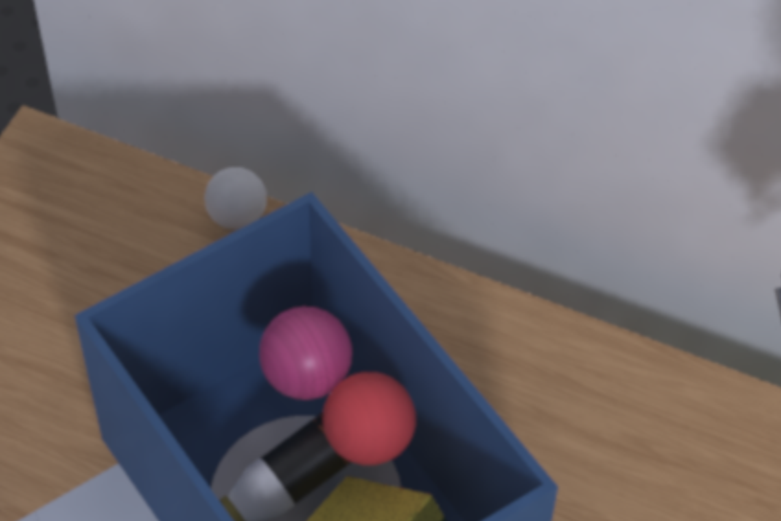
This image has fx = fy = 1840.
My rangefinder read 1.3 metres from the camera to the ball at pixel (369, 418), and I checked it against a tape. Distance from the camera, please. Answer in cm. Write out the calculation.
Distance from the camera = 130.0 cm (from the question)
Answer: 130.0 cm
